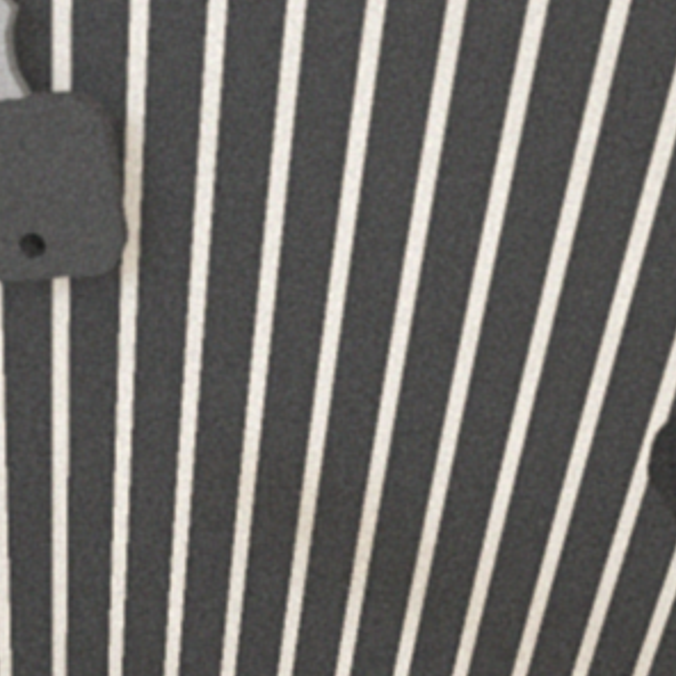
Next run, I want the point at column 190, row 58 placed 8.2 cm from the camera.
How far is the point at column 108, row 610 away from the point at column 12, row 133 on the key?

approx 8.8 cm

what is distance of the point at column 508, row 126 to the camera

11.2 cm or so.

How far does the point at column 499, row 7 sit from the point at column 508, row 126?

About 1.6 cm apart.

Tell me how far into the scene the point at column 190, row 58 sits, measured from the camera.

It's roughly 10.8 cm from the lens.

